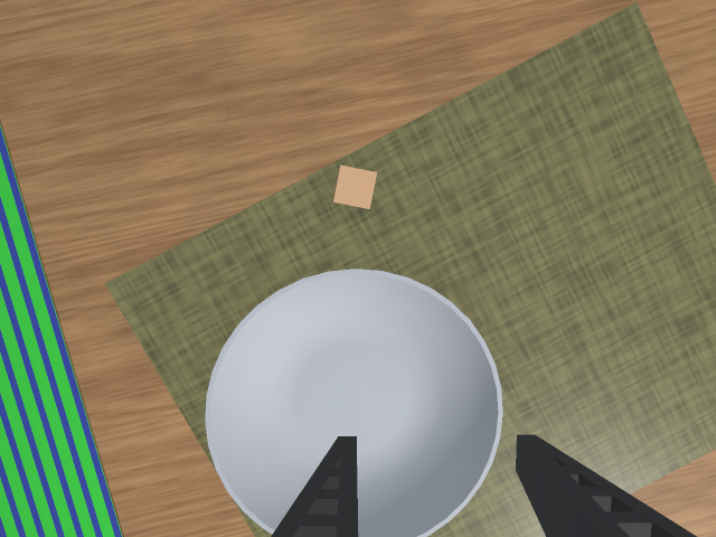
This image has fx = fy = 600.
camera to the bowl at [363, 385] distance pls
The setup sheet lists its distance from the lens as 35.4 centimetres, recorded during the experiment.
35.4 centimetres

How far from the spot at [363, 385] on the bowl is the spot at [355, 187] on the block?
Approx. 11.7 centimetres

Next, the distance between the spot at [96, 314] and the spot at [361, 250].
Approx. 15.8 centimetres

